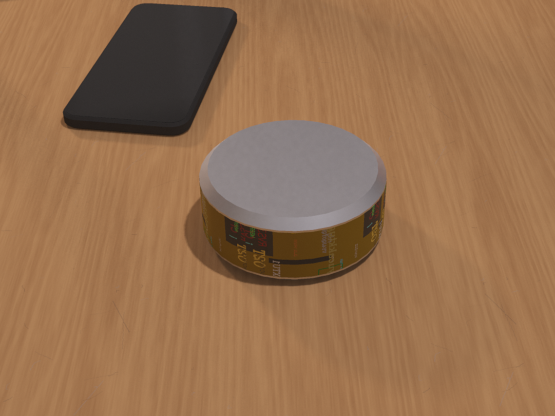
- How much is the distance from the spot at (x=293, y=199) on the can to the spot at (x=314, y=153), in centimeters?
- 3.6 cm
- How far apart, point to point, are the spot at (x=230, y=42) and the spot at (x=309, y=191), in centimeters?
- 21.8 cm
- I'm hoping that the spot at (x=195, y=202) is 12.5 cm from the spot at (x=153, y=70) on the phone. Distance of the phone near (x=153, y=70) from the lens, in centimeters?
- 53.2 cm
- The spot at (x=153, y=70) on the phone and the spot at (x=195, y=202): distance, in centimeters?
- 12.4 cm
